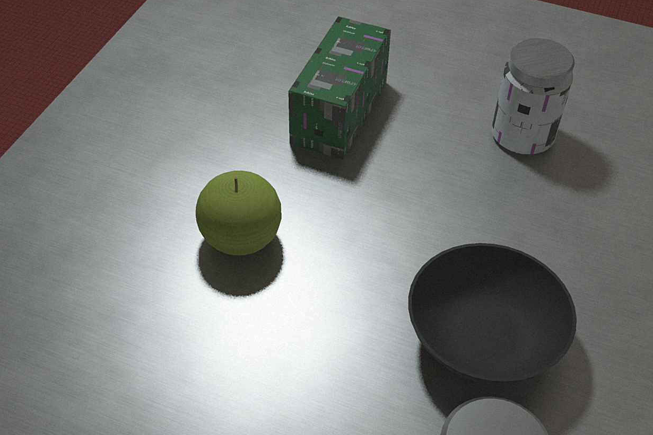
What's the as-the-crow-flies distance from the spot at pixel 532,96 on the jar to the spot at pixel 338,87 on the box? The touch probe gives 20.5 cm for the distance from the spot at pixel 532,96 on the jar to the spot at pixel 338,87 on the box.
20.5 cm.

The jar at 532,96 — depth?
91.3 cm.

